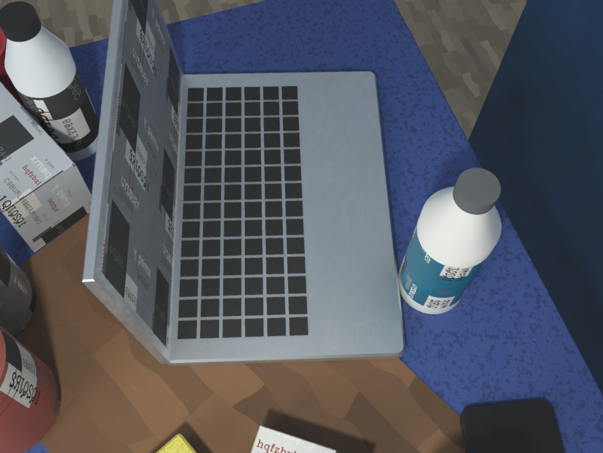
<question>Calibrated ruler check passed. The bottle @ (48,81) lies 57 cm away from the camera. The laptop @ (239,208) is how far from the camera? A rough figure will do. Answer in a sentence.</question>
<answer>The depth is 64 cm.</answer>
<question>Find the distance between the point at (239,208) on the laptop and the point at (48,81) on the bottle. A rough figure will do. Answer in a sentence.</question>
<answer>I get 20 cm.</answer>
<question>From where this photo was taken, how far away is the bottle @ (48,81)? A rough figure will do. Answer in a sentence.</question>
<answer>That's 57 cm.</answer>
